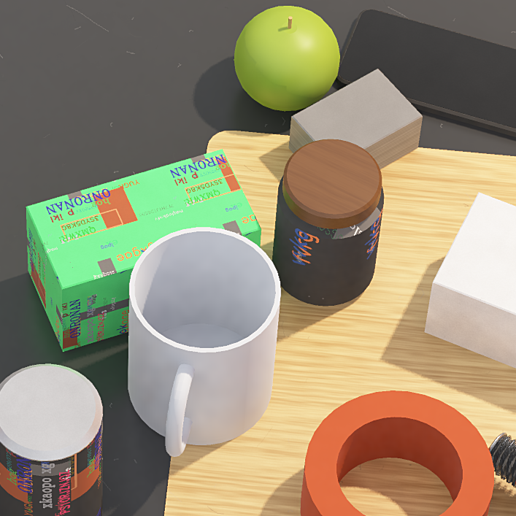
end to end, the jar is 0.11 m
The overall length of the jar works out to 0.11 m.
